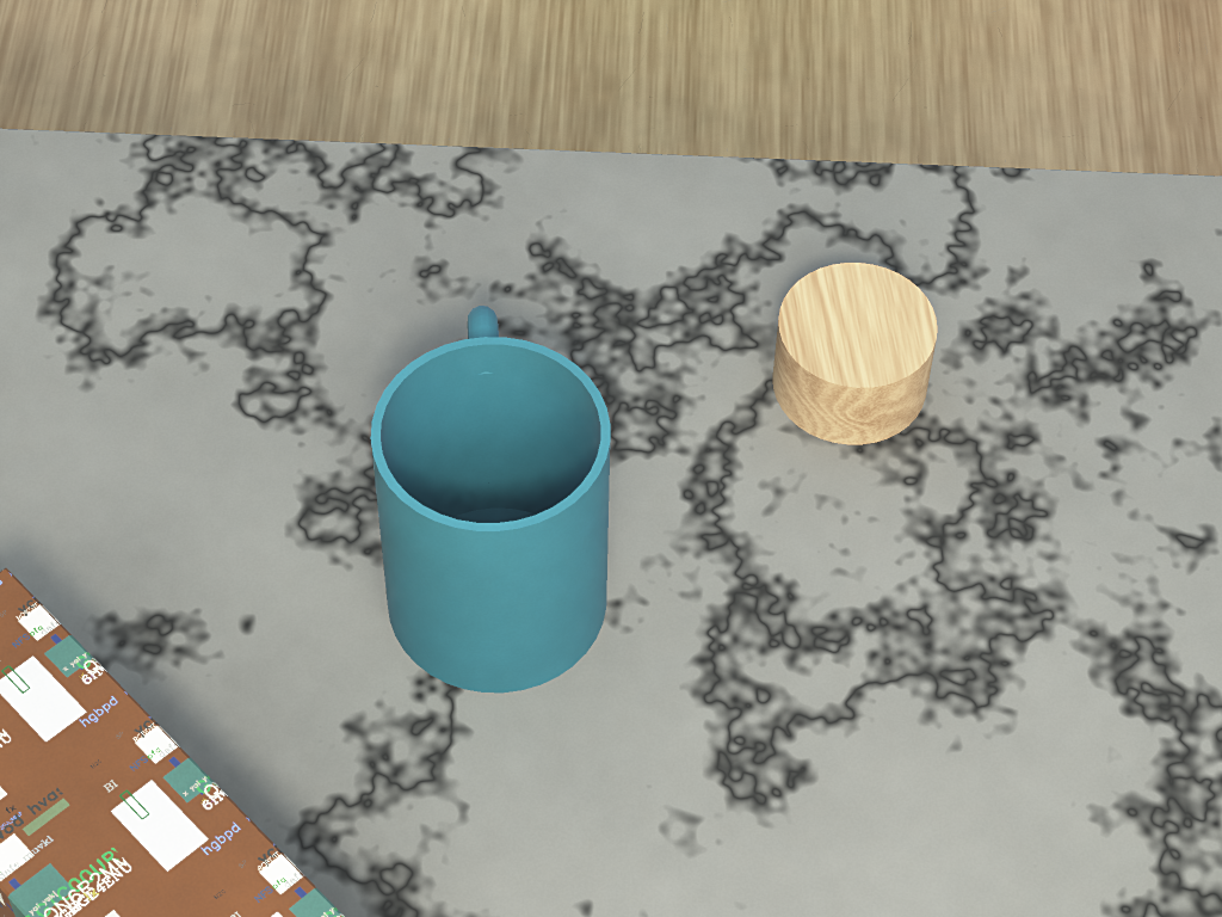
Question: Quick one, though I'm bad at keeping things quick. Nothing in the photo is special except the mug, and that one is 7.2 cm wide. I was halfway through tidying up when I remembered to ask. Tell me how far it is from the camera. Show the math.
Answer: Actual size ≈ 7.2 cm (your figure)
Edges: (377, 499), (608, 499)
Size in pixels = 608 - 377 = 231 px
Focal length ≈ 2710 px
Distance from the camera = focal length × actual size / size in pixels = 2710 × 7.2 / 231 = 84.5 cm
